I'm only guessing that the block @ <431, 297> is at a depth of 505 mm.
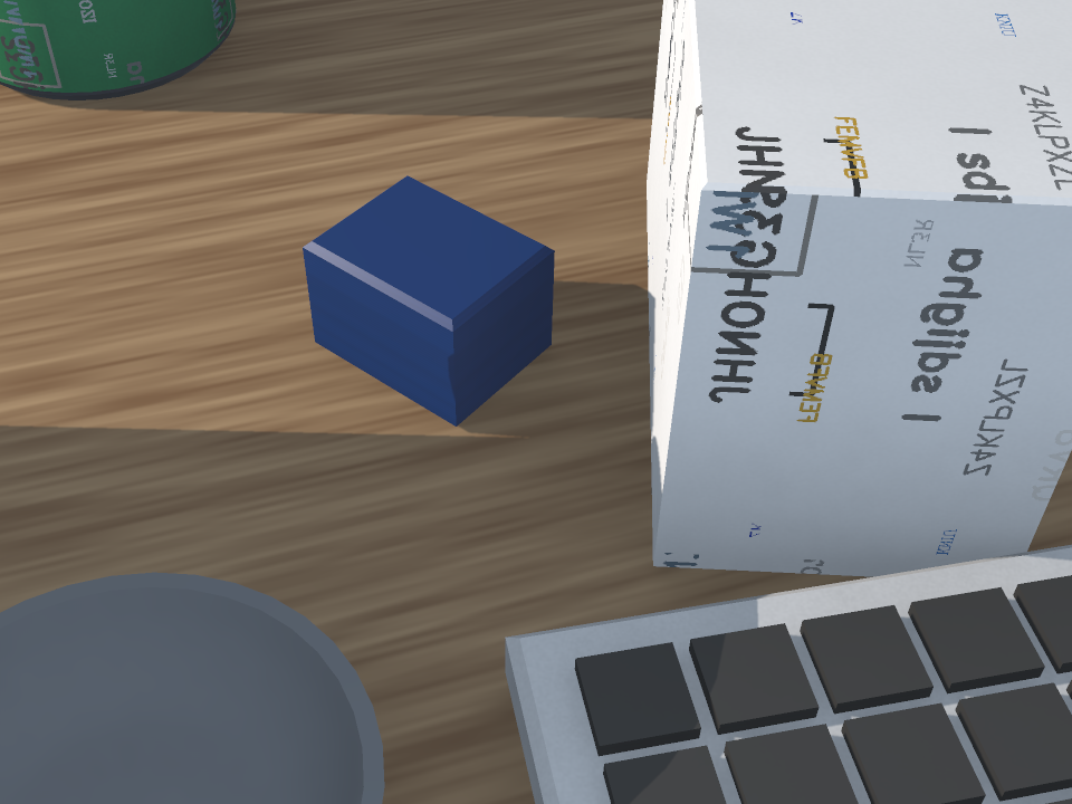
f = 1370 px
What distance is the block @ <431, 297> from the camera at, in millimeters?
I'd estimate 260 mm.
